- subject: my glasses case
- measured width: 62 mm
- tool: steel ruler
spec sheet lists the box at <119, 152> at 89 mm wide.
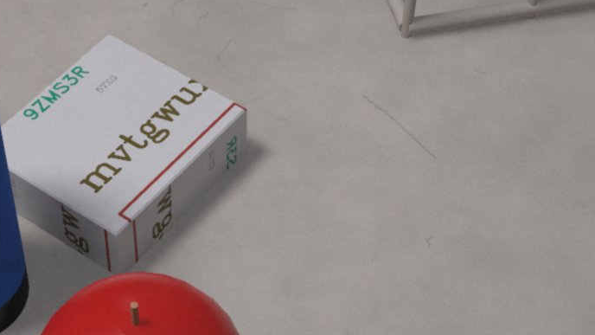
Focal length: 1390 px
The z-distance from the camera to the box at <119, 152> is 560 mm.
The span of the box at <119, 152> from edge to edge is 89 mm.
